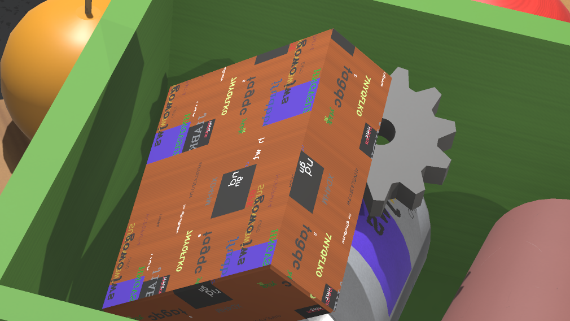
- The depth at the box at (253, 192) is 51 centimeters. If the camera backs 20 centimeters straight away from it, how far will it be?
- That comes to 71 centimeters.
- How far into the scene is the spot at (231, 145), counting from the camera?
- It's 52.8 centimeters away.
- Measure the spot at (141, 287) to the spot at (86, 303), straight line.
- Straight line: 8.5 centimeters.
